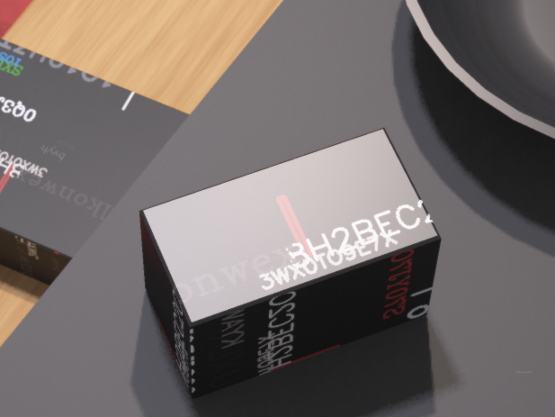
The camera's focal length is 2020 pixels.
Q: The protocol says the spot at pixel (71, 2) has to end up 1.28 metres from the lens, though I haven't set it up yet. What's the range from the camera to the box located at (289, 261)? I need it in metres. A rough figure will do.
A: 0.49 metres.
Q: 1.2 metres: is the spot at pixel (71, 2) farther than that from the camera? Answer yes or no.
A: No.
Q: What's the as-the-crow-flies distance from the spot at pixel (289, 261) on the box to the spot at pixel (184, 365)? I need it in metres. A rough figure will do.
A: 0.04 metres.
